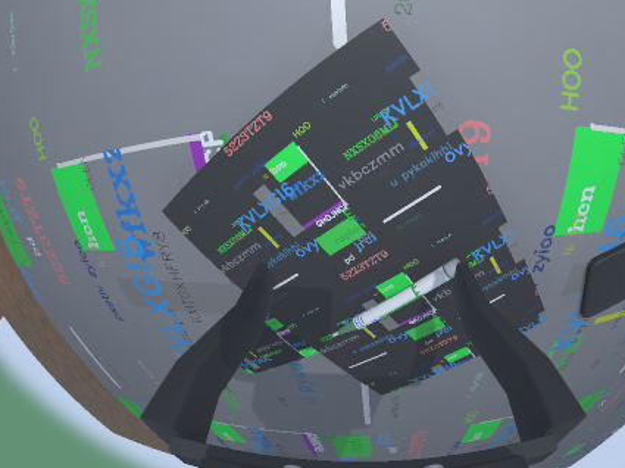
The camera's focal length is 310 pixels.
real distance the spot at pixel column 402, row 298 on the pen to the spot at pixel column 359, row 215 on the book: 5.6 cm.
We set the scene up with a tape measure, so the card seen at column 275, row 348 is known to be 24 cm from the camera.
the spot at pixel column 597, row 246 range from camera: 15.4 cm.
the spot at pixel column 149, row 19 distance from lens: 12.3 cm.
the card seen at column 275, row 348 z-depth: 24 cm.
